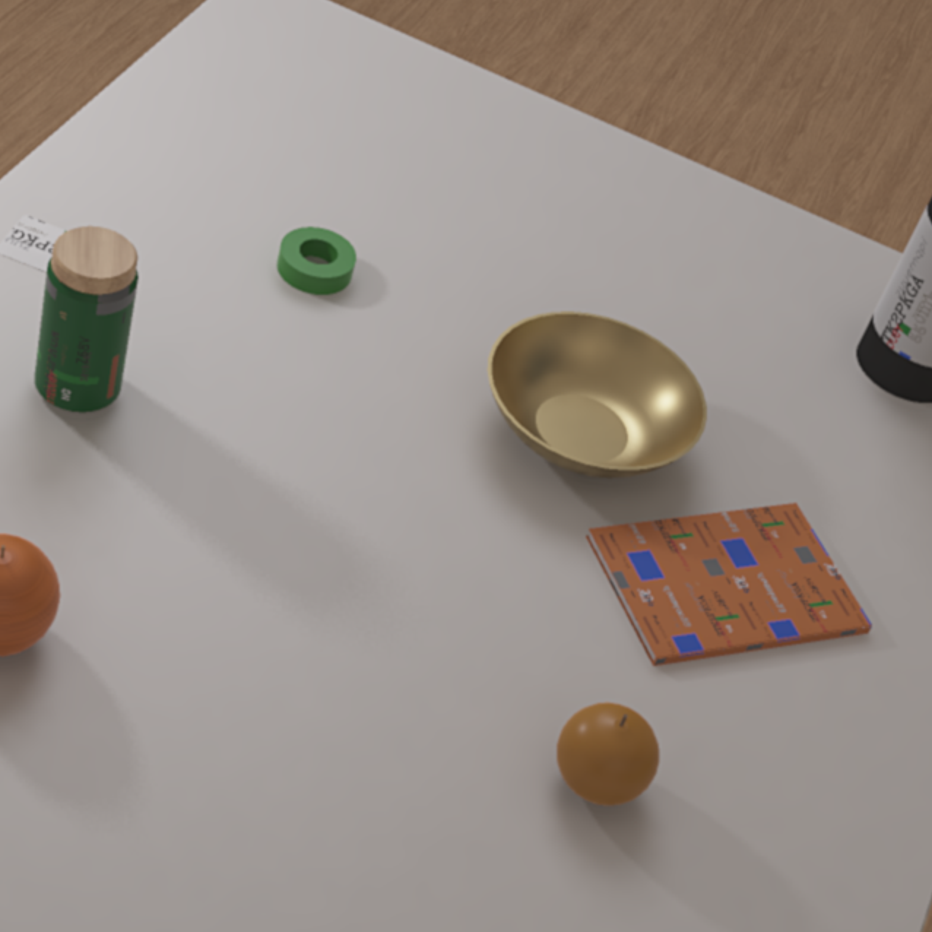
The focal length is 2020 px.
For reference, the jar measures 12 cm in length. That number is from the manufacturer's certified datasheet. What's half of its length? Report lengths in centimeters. 6 cm
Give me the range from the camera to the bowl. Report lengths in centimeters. 138 cm
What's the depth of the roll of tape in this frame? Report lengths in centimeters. 140 cm
